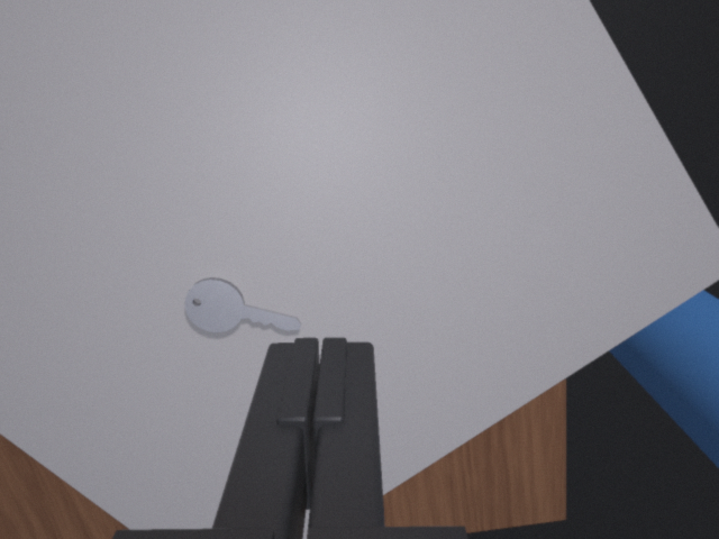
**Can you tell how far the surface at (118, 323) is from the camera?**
25 cm

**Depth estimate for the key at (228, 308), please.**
24.6 cm

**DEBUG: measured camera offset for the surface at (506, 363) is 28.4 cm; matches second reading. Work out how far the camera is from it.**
28.4 cm

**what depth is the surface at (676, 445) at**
138.8 cm

